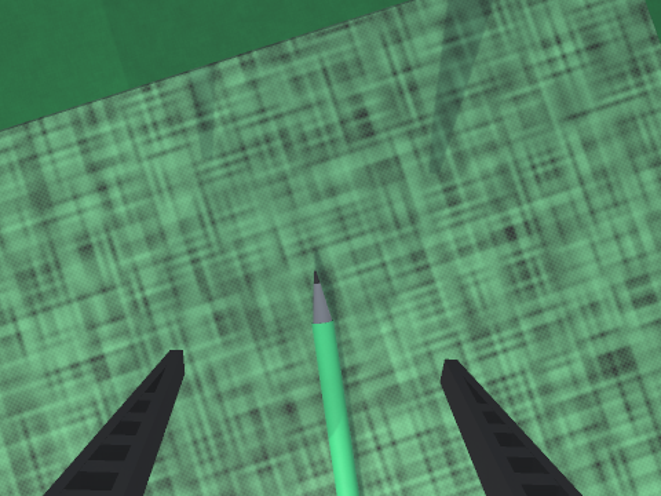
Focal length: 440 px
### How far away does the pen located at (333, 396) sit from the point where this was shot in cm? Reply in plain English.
Along the camera's viewing axis, the pen located at (333, 396) is 20.3 centimeters out.

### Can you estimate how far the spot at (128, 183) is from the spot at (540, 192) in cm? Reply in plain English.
A string stretched from the spot at (540, 192) to the spot at (128, 183) would measure 20.1 centimeters.

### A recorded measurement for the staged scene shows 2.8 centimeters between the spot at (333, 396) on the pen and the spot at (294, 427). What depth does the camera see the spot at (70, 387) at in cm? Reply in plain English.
The spot at (70, 387) is at a depth of 20.5 centimeters.

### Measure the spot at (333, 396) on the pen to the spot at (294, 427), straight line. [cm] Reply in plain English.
Taking depth into account, the spot at (333, 396) on the pen and the spot at (294, 427) are 2.8 centimeters apart.

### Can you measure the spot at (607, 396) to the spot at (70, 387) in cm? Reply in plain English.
In the real scene, the spot at (607, 396) and the spot at (70, 387) are separated by 26 centimeters, point to point.

